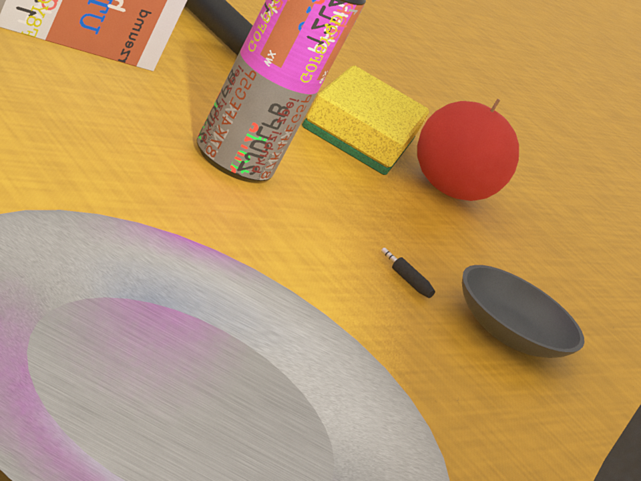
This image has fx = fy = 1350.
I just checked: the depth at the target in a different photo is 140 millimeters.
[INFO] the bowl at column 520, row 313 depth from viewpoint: 851 millimeters
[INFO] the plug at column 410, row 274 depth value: 815 millimeters
